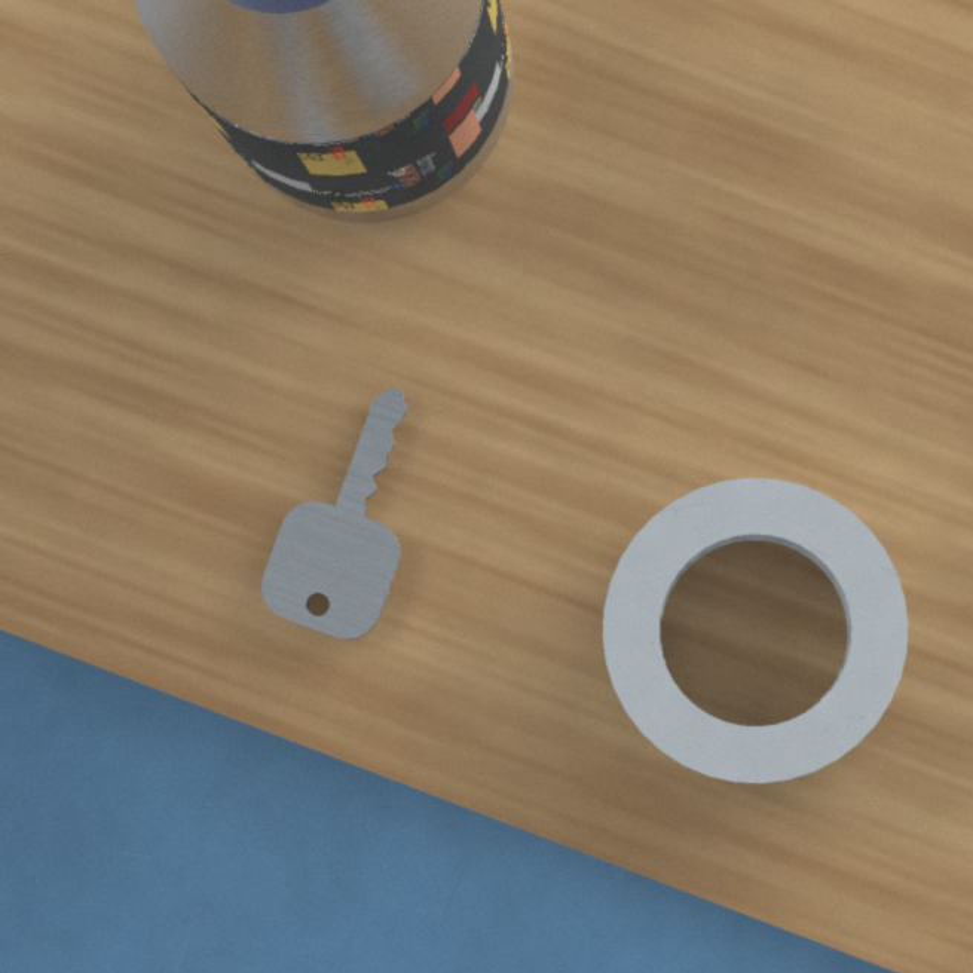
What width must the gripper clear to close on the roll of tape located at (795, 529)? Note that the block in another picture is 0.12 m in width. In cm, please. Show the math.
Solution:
Depth ~ 64.8 cm
Endpoints: (603, 630), (906, 630)
Apparent size = 906 - 603 = 303 px
Focal length ~ 3910 px
Actual size = depth * apparent size / focal length = 64.8 * 303 / 3910 = 5.0 cm
